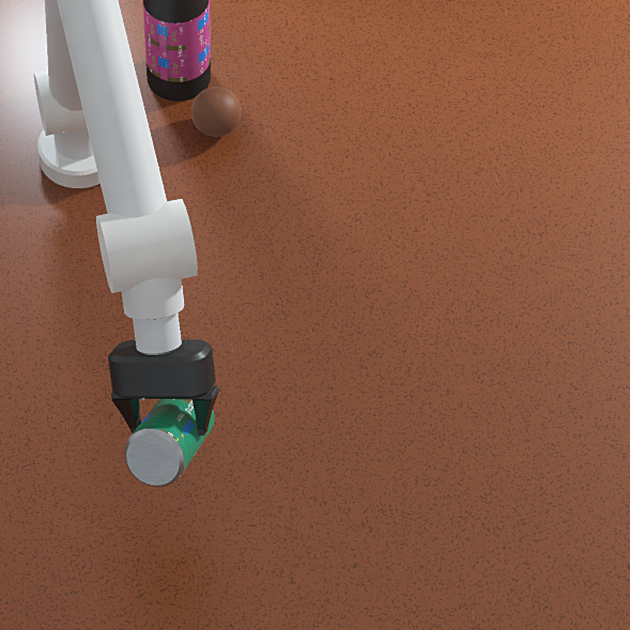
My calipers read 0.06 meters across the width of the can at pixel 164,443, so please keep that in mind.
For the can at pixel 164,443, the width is 0.06 meters.
